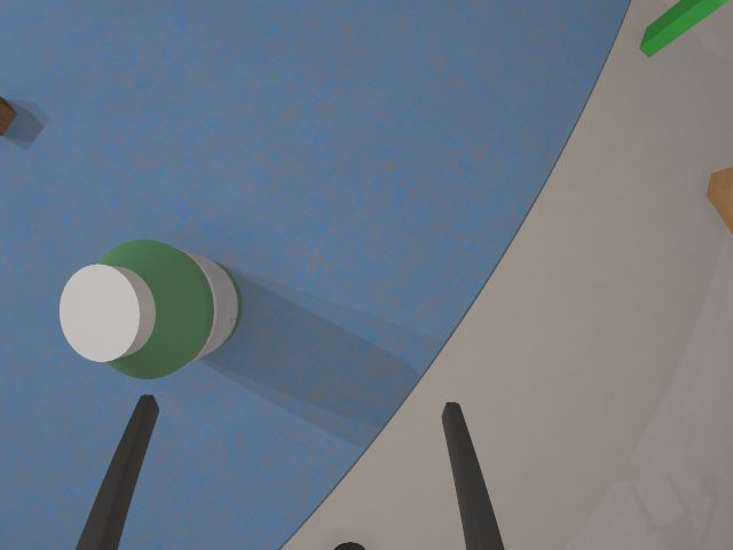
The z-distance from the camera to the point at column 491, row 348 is 92.3 centimetres.
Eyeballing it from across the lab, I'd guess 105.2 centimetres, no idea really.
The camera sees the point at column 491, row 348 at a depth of 92.3 centimetres.
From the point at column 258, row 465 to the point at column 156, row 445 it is 6.4 centimetres.
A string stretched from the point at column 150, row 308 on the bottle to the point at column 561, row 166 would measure 108.7 centimetres.
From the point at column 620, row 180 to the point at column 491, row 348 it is 63.3 centimetres.
